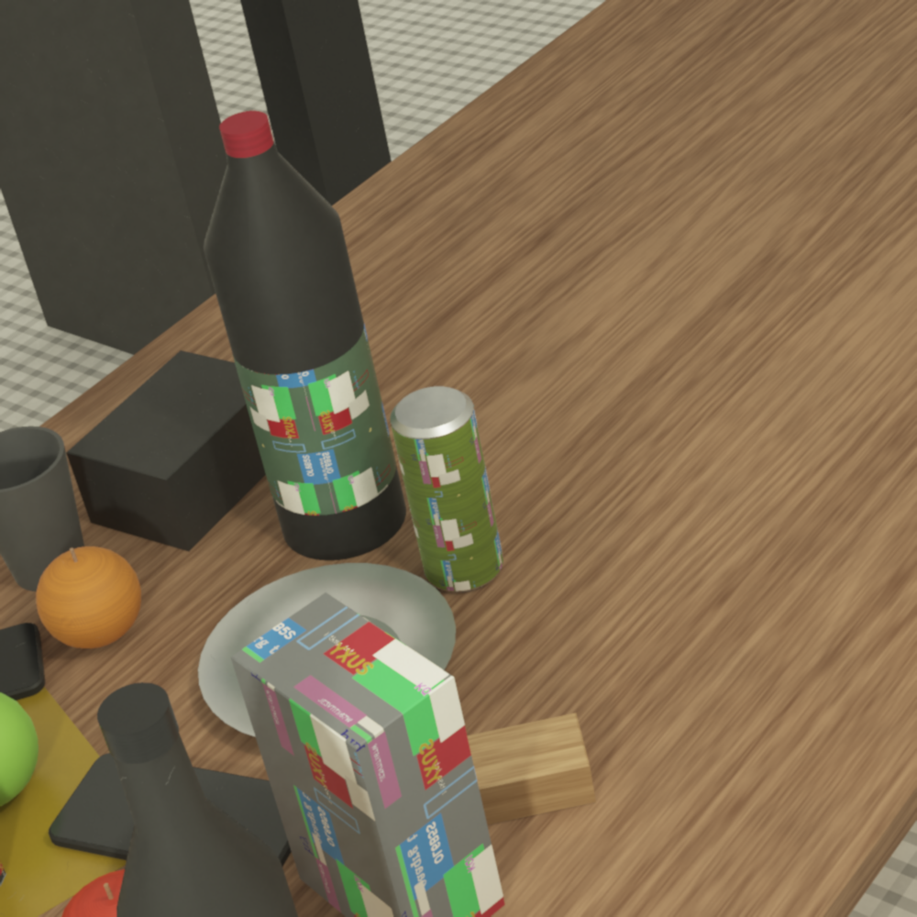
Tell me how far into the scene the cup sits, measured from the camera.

About 1.33m.

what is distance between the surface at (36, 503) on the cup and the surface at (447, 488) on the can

About 0.29m.

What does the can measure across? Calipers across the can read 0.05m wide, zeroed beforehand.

No need to estimate: it's 0.05m.

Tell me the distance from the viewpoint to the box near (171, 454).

The depth is 1.31m.

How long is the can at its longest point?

0.13m.

